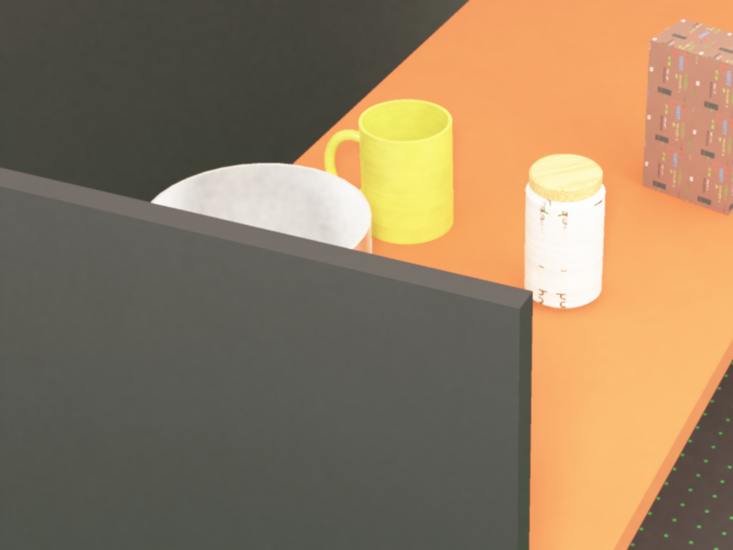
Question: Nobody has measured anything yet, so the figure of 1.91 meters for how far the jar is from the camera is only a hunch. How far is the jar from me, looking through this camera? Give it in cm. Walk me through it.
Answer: Actual size: about 6.9 cm
Opposite edges: (526, 231), (603, 232)
Size in pixels = sqrt((603 - 526)^2 + (232 - 231)^2) = 77 px
Focal length: about 1830 px
Depth = focal length * actual size / size in pixels = 1830 * 6.9 / 77 = 164.0 cm
